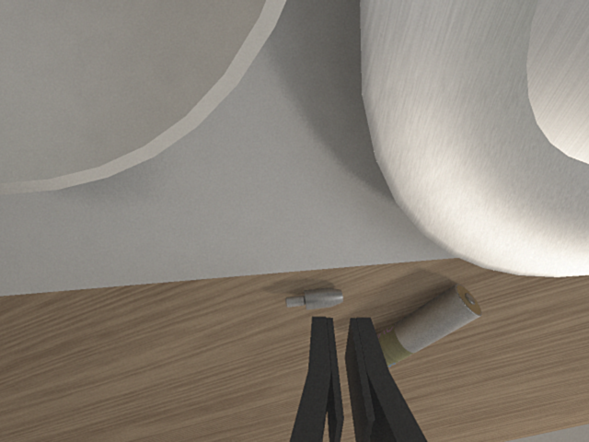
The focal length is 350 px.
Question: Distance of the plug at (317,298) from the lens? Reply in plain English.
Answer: The plug at (317,298) is at a depth of 0.188 metres.

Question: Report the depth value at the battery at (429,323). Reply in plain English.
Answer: In camera coordinates, the battery at (429,323) has a depth of 0.204 metres.

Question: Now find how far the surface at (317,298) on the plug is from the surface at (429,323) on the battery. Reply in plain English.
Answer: Measured point to point, the surface at (429,323) on the battery and the surface at (317,298) on the plug are 0.071 metres apart.

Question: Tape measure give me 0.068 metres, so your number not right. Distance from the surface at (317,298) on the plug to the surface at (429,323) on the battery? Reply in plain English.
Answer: Straight-line distance, the surface at (429,323) on the battery to the surface at (317,298) on the plug: 0.068 metres.

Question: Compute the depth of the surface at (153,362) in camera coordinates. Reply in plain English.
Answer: Relative to the camera, the surface at (153,362) sits at a depth of 0.226 metres.

